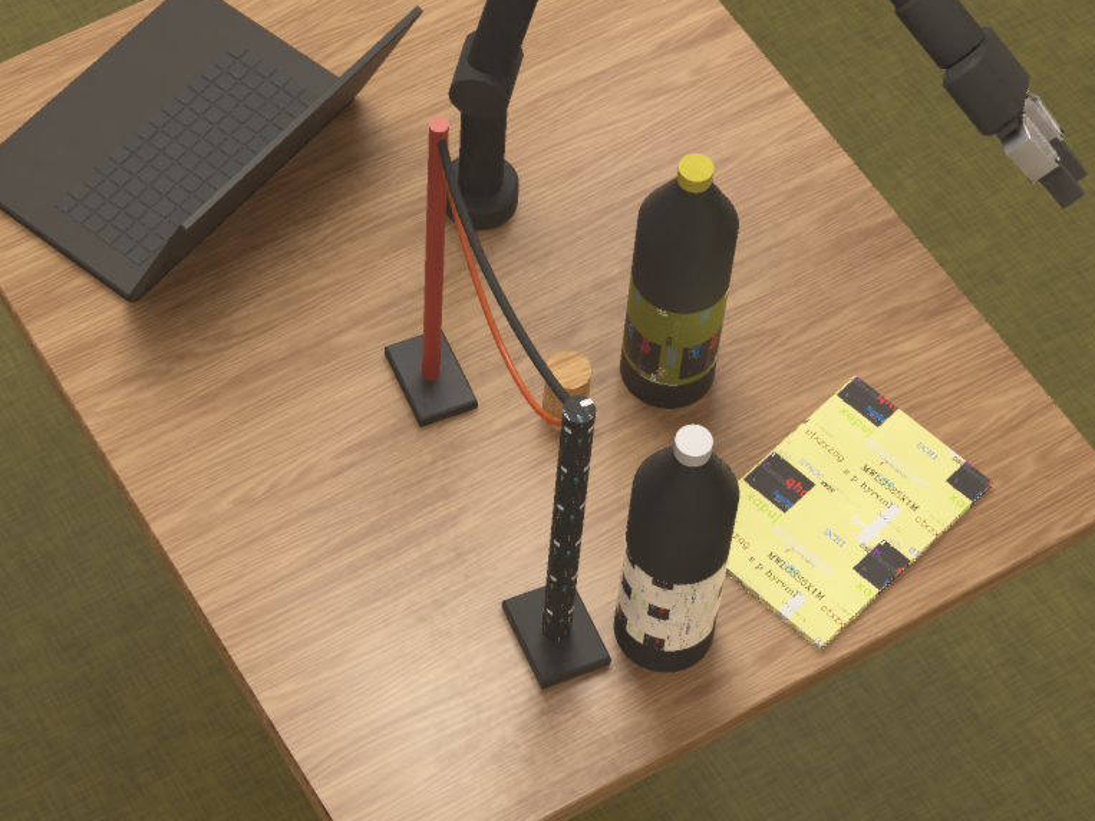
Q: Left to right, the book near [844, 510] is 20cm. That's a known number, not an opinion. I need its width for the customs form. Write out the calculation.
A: True size ≈ 20.0 cm, as given
No estimate is needed, so the answer is 20.0 cm.
